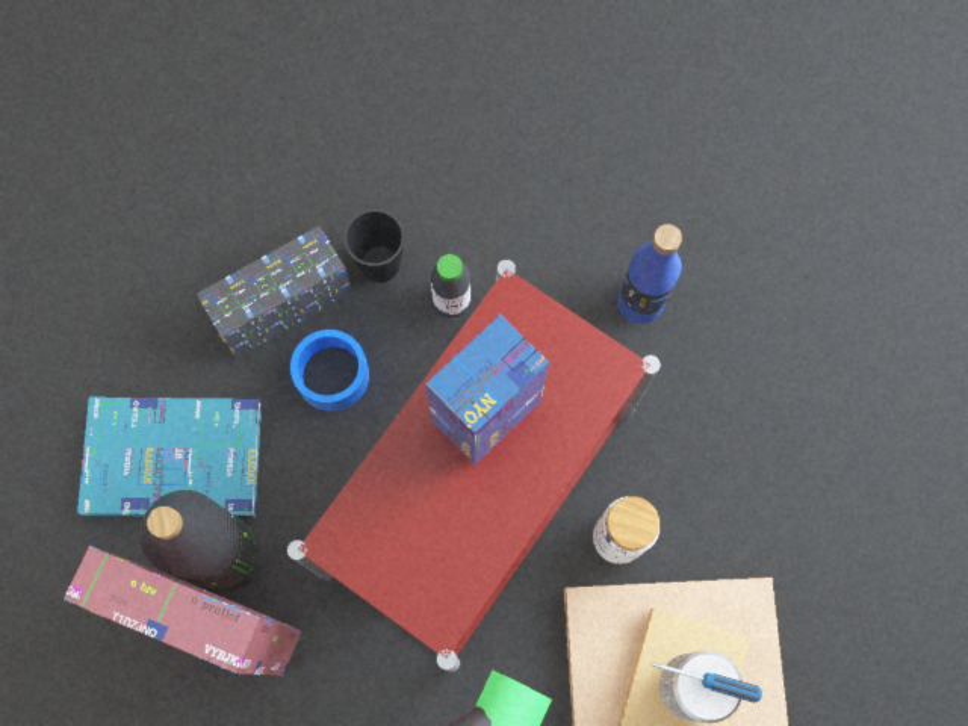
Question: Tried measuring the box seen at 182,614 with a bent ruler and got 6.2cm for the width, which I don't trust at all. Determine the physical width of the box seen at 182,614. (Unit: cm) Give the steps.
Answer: Distance from the camera ≈ 115.7 cm
Edge pixels: (170, 645), (194, 586)
Apparent size = √((194 − 170)² + (645 − 586)²) = 64 px
Focal length ≈ 1190 px
Physical size = distance from the camera × apparent size ÷ focal length = 115.7 × 64 ÷ 1190 = 6.2 cm
